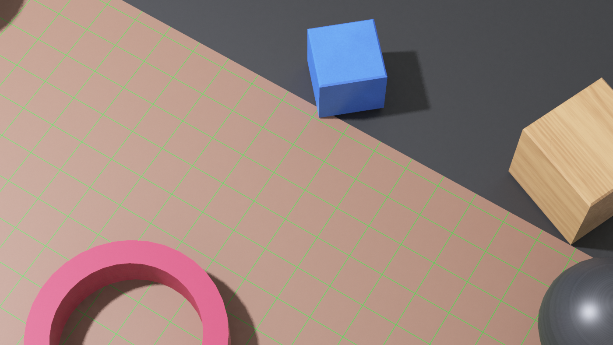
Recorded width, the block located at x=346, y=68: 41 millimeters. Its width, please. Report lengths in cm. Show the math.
True size ≈ 4.1 cm (your figure)
Answer: 4.1 cm
